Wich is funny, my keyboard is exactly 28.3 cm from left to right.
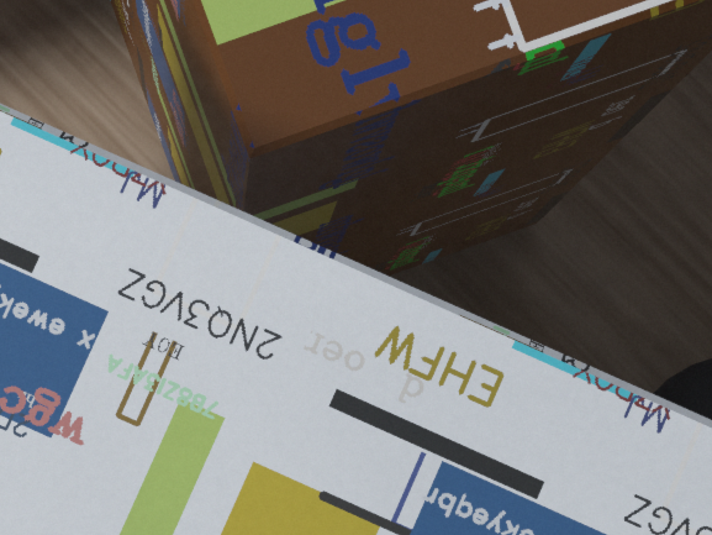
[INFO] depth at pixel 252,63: 25.3 cm
